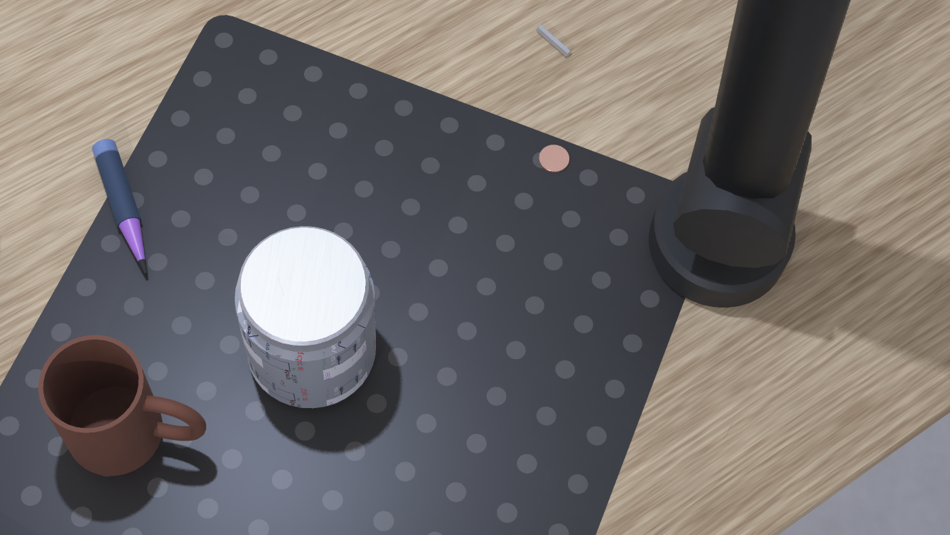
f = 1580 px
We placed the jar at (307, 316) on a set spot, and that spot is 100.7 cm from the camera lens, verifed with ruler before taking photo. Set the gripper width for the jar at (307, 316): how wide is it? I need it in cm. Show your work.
Distance from the camera = 100.7 cm (as stated)
Edges: (237, 318), (374, 315)
Apparent size = sqrt((374 - 237)^2 + (318 - 315)^2) = 137 px
True size = distance from the camera * apparent size / focal length = 100.7 * 137 / 1580 = 8.7 cm
